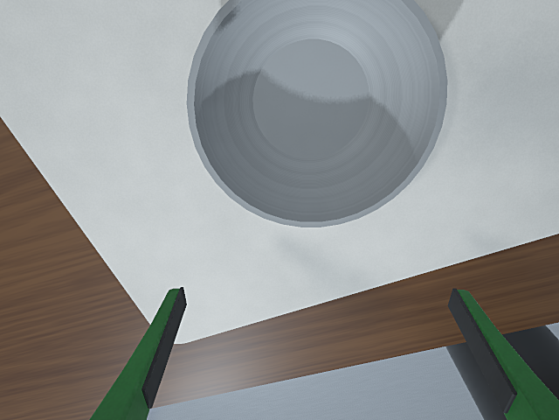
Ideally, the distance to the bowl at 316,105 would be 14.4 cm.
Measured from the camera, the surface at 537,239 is 21.4 cm away.
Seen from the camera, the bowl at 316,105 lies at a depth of 17.5 cm.
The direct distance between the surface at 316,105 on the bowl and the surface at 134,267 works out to 14.5 cm.
